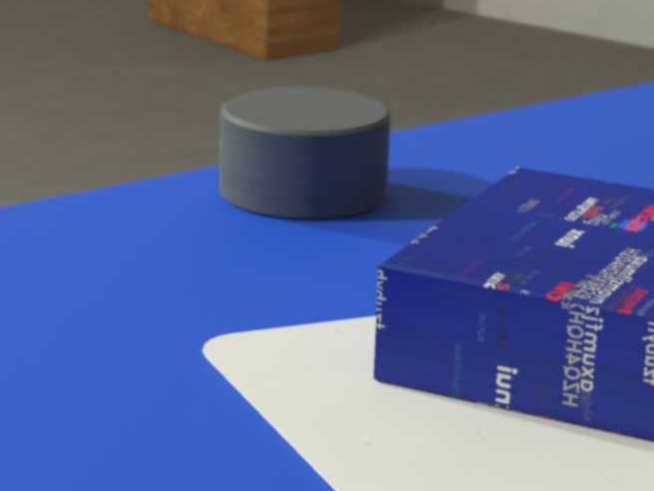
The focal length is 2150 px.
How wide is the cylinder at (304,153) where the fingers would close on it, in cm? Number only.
4.5

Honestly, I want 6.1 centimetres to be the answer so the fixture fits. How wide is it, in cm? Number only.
4.5

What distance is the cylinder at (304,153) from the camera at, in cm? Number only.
56.2

